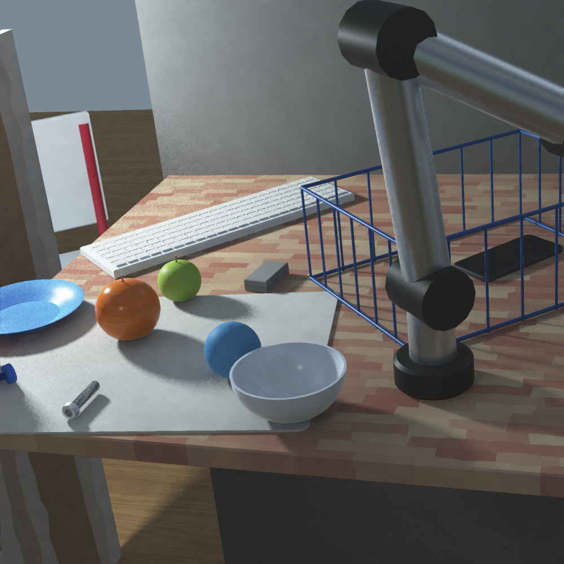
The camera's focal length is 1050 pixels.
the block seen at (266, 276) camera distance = 1448 mm
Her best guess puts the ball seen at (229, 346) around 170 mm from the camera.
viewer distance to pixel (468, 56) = 984 mm
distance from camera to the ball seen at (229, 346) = 1187 mm
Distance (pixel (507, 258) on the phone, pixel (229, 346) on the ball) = 461 mm
